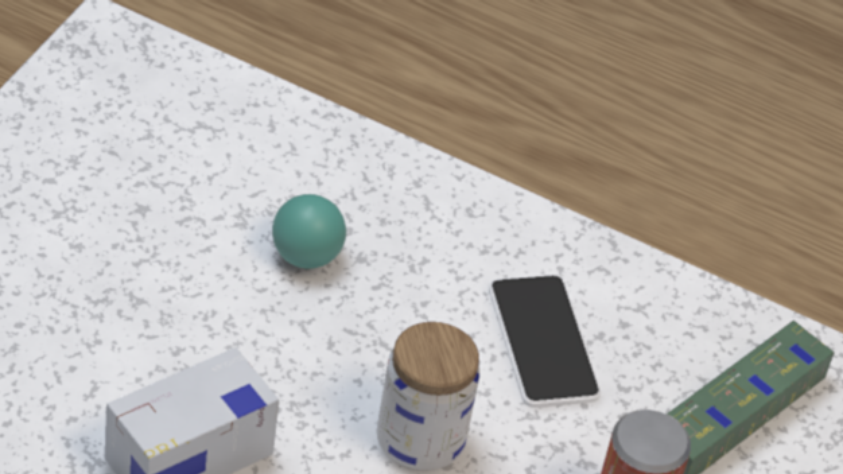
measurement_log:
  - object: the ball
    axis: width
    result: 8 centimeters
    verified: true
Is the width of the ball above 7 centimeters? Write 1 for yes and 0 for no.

1

